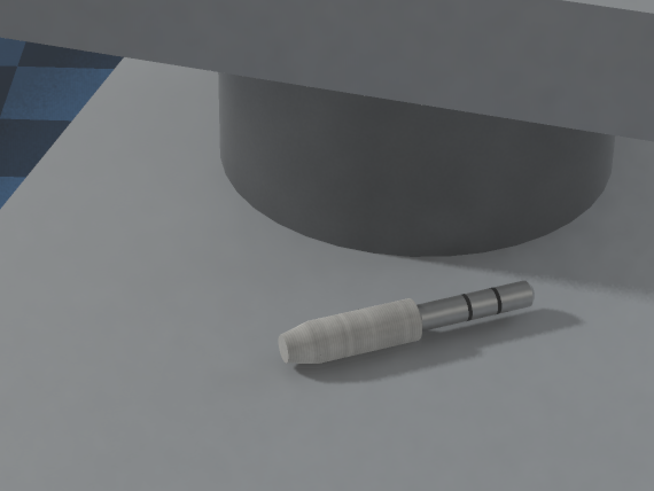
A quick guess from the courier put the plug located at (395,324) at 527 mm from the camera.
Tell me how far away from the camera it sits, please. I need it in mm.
Approximately 456 mm.
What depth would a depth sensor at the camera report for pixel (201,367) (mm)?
About 455 mm.
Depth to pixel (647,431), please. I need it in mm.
The depth is 438 mm.
